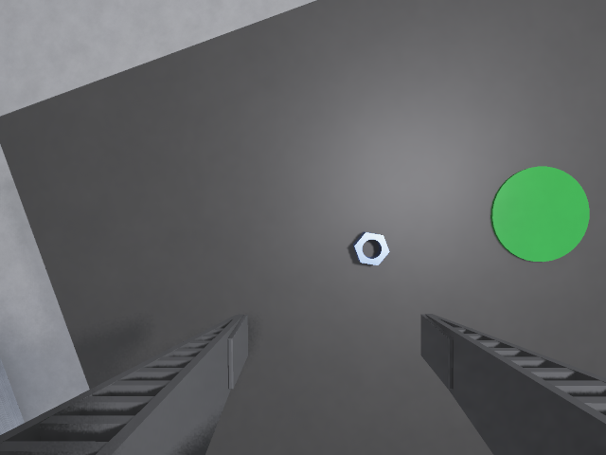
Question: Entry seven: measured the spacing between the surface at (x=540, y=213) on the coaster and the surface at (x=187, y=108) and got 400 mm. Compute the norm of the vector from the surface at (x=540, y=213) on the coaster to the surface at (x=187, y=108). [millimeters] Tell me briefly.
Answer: Based on your figure, 400 mm.

